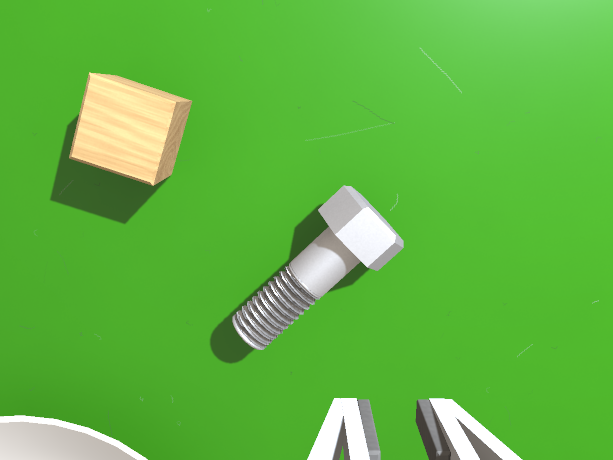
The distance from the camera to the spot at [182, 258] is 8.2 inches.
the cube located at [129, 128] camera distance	6.7 inches
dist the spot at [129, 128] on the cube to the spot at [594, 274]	6.8 inches
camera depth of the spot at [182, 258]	8.2 inches
